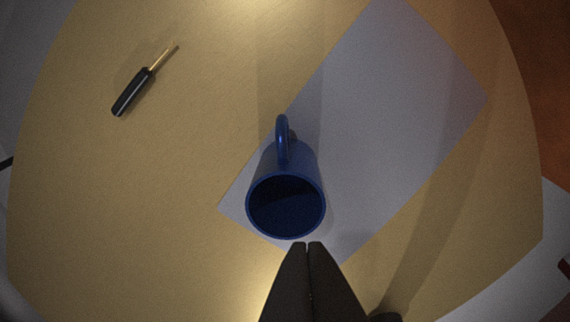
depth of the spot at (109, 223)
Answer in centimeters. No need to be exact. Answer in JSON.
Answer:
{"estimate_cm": 35}
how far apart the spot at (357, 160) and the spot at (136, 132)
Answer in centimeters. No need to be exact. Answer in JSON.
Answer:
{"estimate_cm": 29}
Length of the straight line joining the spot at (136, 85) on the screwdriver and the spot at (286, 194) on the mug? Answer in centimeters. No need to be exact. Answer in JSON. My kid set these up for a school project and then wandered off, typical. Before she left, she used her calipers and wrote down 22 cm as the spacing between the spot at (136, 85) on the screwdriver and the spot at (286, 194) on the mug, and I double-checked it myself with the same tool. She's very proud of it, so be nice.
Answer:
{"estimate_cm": 22}
